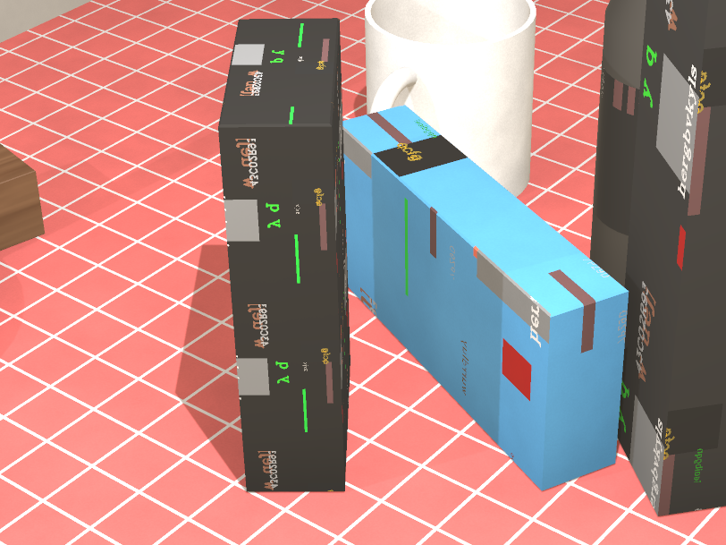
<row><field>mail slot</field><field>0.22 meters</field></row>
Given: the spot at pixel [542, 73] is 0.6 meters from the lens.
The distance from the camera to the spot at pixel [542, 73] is 0.6 meters.
